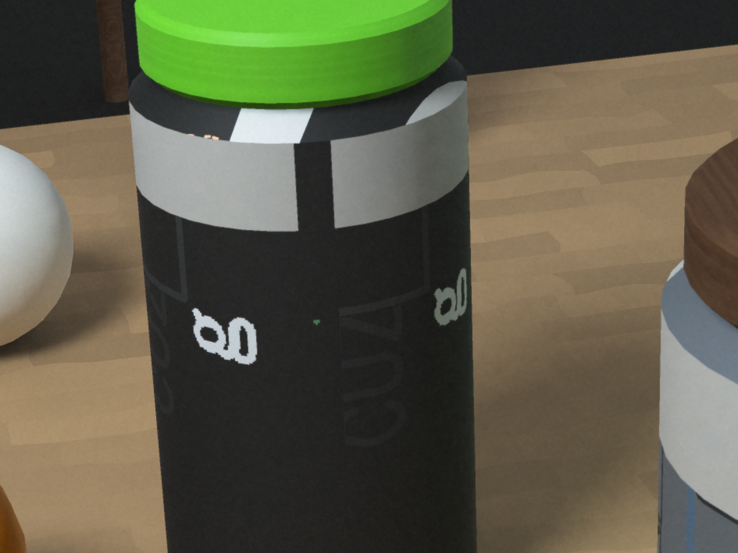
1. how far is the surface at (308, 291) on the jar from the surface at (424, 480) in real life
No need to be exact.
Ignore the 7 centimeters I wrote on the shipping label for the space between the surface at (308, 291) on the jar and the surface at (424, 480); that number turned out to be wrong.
5 centimeters
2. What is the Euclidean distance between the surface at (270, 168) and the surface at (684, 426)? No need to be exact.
11 centimeters
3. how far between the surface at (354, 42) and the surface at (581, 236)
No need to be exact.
26 centimeters
